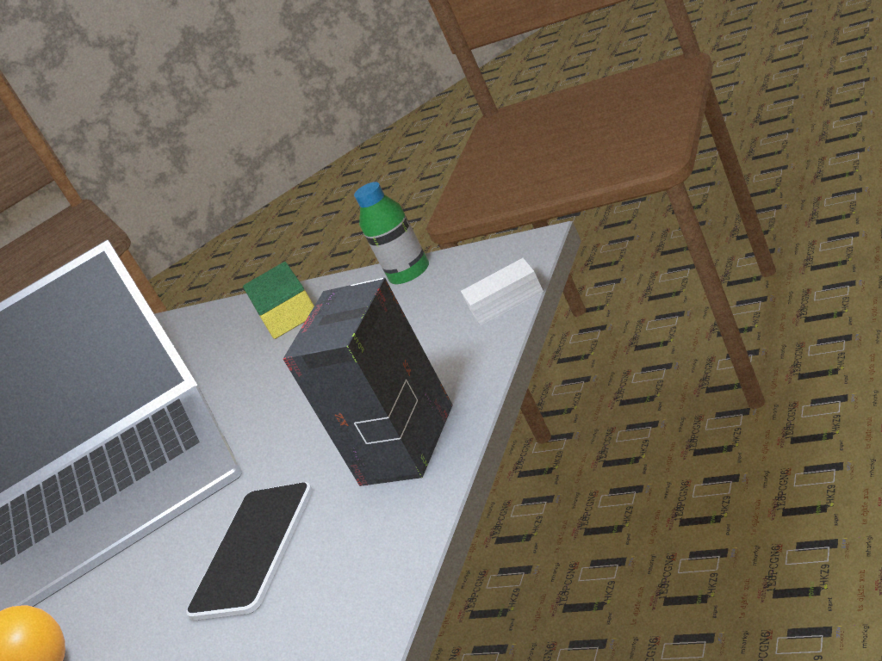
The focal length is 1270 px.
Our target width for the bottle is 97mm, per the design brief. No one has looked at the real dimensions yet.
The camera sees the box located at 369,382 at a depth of 1036mm.
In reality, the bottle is 48mm wide.
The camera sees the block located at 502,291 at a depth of 1246mm.
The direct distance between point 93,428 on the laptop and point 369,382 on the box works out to 463mm.
